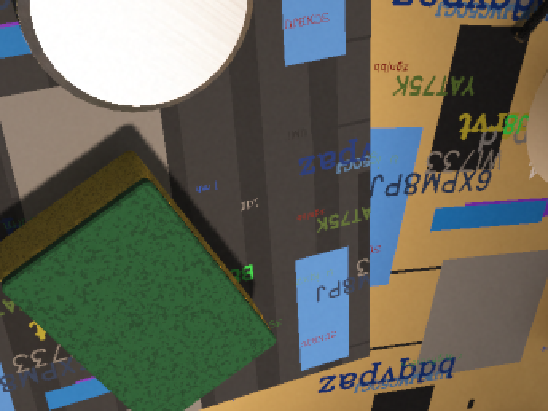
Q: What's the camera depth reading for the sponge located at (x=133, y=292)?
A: Approximately 33.3 cm
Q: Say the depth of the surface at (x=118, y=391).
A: Approximately 35.4 cm
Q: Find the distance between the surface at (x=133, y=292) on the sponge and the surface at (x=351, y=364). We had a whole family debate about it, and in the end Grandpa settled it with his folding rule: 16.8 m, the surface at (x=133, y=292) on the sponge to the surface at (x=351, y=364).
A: I think there's been a mix-up: it looks like 16.8 cm, not 16.8 m.
